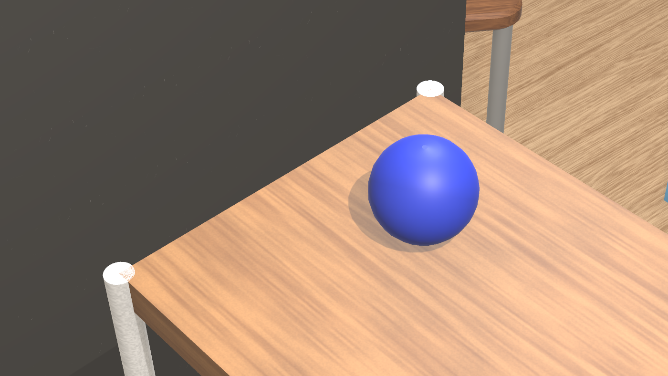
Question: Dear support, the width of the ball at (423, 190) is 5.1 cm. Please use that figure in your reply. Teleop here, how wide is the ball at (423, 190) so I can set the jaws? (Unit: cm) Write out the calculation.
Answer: Physical size = 5.1 cm (given)
No estimate is needed, so the answer is 5.1 cm.
